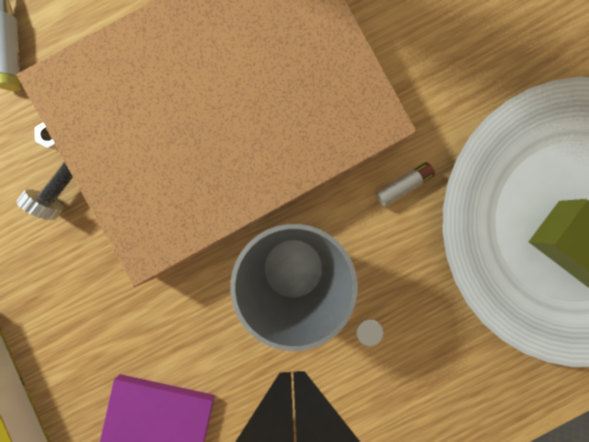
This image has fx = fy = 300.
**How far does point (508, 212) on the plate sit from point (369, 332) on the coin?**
16 centimetres

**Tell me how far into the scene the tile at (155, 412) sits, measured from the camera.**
25.6 centimetres

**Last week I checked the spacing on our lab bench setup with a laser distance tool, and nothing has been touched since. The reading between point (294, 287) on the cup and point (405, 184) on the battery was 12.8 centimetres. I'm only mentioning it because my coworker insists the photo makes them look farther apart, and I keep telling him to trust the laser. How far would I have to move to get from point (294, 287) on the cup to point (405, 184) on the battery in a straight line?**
12.8 centimetres

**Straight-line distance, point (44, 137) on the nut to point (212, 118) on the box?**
15.4 centimetres

